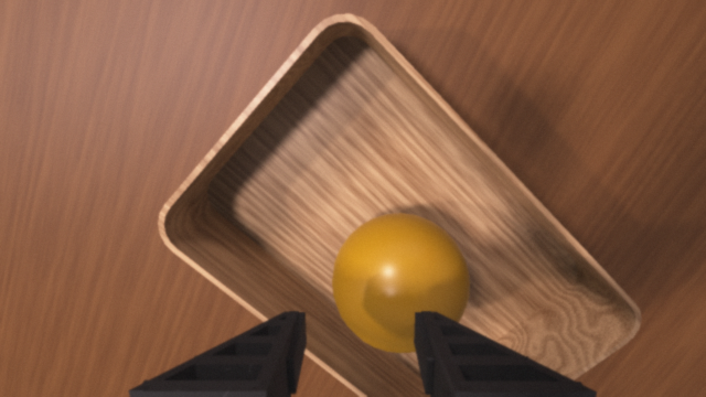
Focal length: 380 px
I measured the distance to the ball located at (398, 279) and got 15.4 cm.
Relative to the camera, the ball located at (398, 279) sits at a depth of 15.4 cm.
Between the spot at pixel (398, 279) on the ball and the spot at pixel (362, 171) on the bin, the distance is 7 cm.
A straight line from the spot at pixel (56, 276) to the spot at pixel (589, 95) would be 32 cm long.
